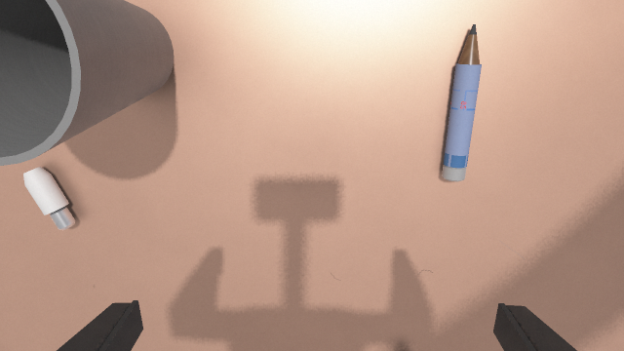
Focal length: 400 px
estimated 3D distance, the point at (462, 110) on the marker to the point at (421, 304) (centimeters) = 13.9
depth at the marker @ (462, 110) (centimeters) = 22.4
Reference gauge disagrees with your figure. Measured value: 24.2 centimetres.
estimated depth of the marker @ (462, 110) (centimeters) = 24.2
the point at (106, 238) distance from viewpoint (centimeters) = 29.7
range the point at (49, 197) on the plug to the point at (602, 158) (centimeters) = 37.1
